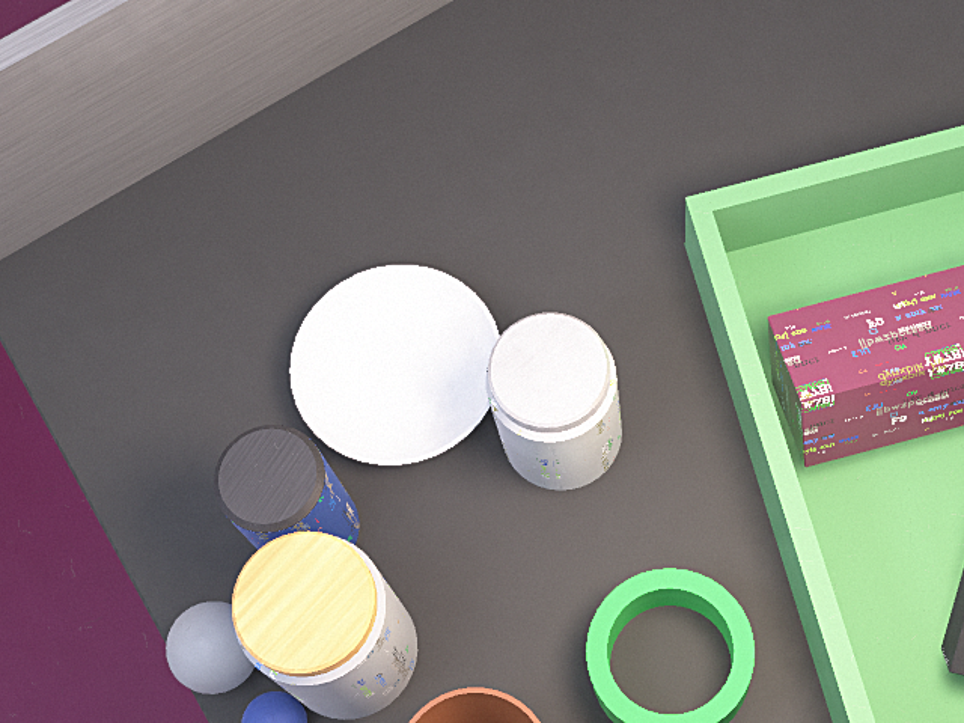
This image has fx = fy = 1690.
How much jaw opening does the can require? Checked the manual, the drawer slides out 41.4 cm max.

7.6 cm

